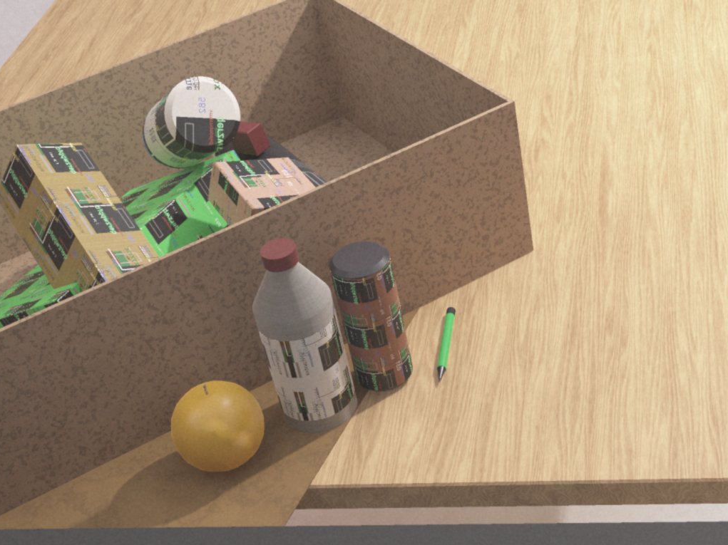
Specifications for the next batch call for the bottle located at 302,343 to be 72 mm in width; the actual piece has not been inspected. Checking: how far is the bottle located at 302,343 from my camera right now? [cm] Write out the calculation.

Real size ≈ 6.6 cm
Opposite edges: (262, 344), (339, 325)
Size in the image = √((339 − 262)² + (344 − 325)²) = 79 px
Focal length ≈ 1340 px
Distance from the camera = focal length × real size / size in the image = 1340 × 6.6 / 79 = 111.9 cm
